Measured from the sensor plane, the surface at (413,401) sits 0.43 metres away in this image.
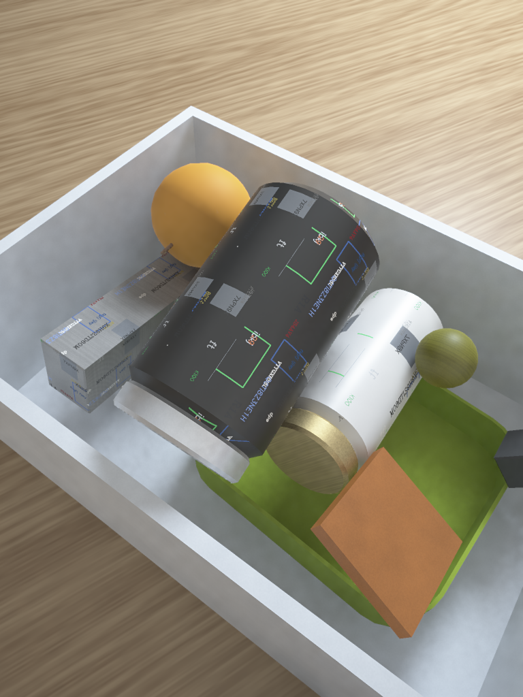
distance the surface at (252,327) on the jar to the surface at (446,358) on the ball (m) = 0.12
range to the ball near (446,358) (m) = 0.32
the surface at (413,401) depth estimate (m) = 0.43
